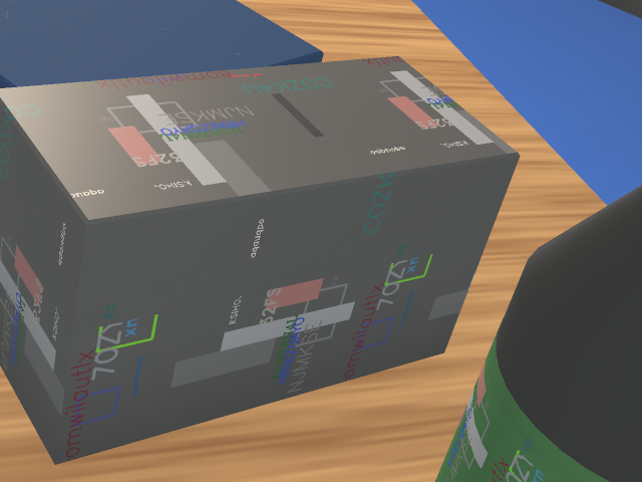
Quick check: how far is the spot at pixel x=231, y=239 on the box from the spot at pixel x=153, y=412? In the real scene, the spot at pixel x=231, y=239 on the box and the spot at pixel x=153, y=412 are separated by 0.056 m, point to point.
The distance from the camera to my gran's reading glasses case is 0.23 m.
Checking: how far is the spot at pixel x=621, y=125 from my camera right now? The spot at pixel x=621, y=125 has a depth from the camera of 2.341 m.
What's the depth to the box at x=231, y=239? The range from the camera to the box at x=231, y=239 is 0.268 m.
